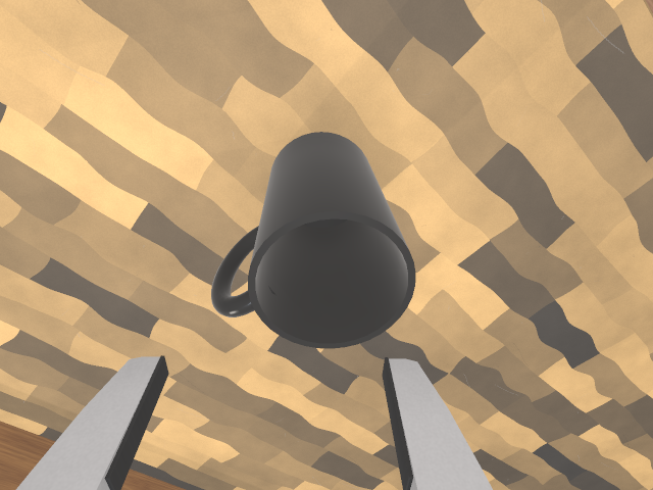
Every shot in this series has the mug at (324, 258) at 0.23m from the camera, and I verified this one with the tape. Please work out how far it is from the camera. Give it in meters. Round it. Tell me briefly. Depth: 0.23m.
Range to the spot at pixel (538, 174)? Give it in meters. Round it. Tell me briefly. Depth: 0.26m.
